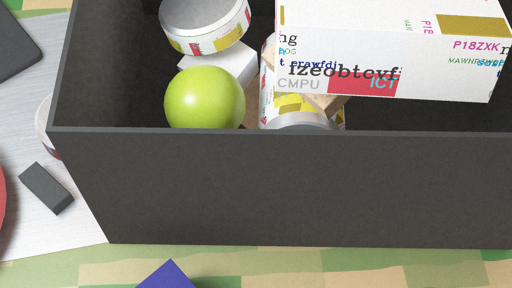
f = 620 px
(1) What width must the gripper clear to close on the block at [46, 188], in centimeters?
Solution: 2.5 centimetres
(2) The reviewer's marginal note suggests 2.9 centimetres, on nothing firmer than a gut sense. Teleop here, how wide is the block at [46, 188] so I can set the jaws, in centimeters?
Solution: 2.5 centimetres
